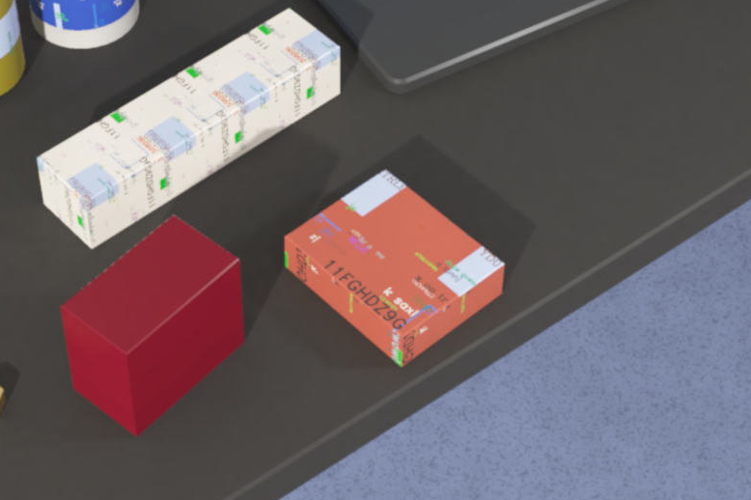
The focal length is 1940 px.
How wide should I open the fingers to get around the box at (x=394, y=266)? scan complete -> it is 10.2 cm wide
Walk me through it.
True span = 10.2 cm (your figure)
No estimate is needed, so the answer is 10.2 cm.
